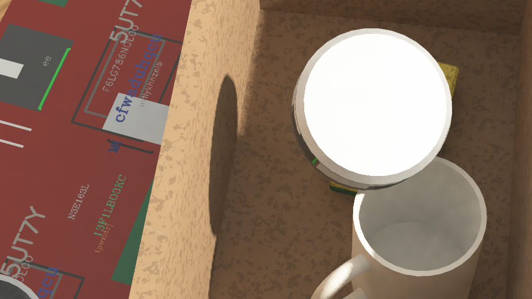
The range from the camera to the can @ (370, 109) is 66.7 cm.
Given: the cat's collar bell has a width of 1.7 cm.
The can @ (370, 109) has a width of 8.4 cm.
